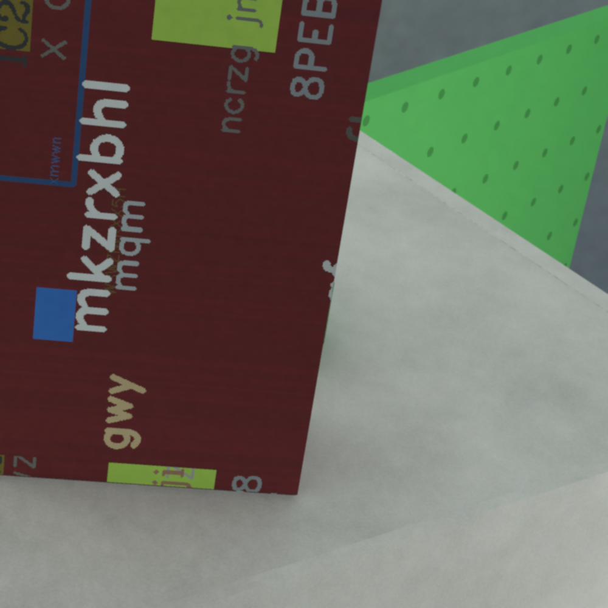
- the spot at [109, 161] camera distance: 38.6cm
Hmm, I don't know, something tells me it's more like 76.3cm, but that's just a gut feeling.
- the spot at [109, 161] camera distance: 38.6cm
